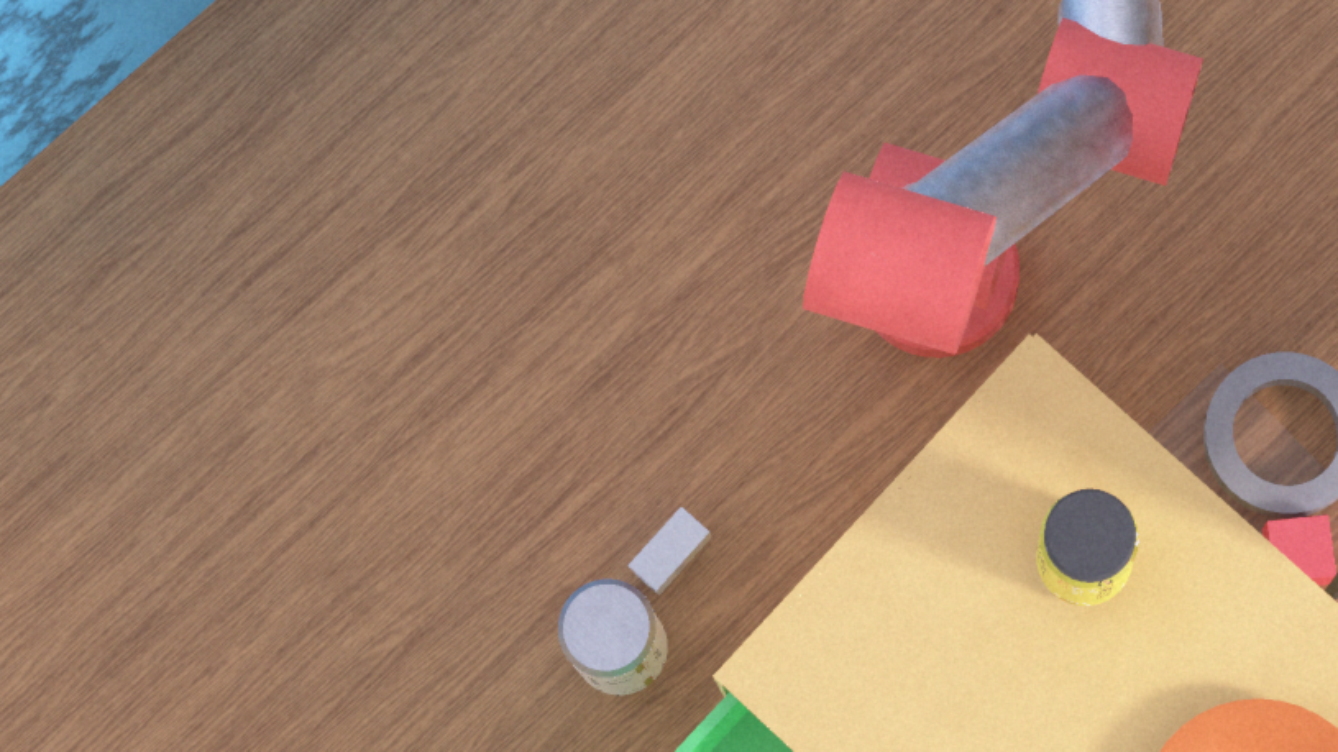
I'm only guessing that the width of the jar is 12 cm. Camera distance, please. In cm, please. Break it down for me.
Physical size ≈ 5.8 cm
Endpoints: (1040, 539), (1134, 555)
Size in pixels = √((1134 - 1040)² + (555 - 539)²) = 95 px
Focal length ≈ 3870 px
Depth = focal length × physical size / size in pixels = 3870 × 5.8 / 95 = 236.3 cm
